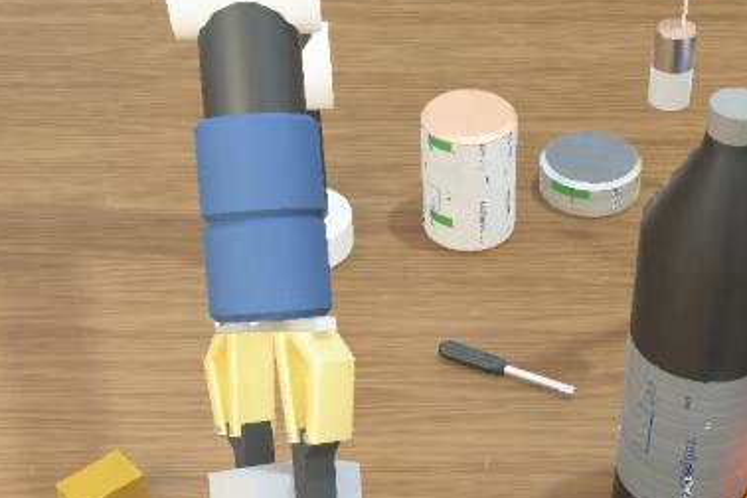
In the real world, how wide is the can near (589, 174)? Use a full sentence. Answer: Measured across, the can near (589, 174) comes to 81 mm.
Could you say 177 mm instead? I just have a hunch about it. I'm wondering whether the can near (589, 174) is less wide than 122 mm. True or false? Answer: True.
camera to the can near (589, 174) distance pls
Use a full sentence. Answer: Along the camera's viewing axis, the can near (589, 174) is 1135 mm out.
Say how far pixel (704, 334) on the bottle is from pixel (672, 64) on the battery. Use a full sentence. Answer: The Euclidean distance from pixel (704, 334) on the bottle to pixel (672, 64) on the battery measures 181 mm.
